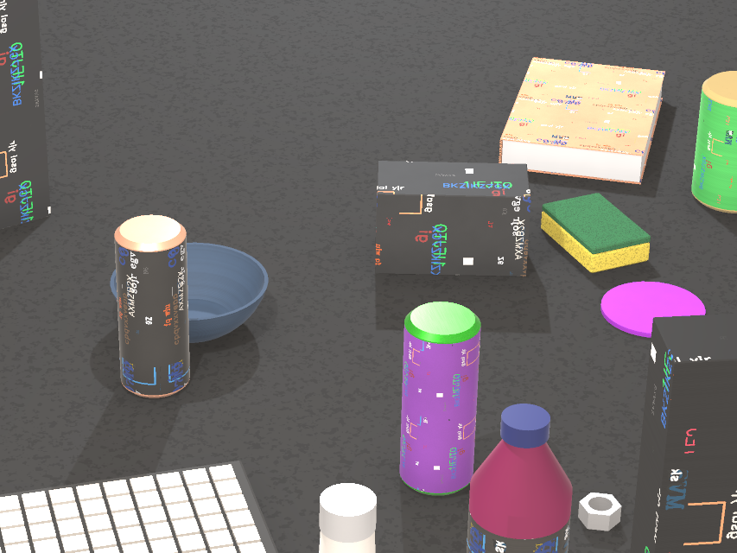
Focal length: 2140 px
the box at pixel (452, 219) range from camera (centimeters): 178
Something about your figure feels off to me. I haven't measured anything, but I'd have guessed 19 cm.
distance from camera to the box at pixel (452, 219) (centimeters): 178
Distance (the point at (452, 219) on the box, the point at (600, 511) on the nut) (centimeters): 37
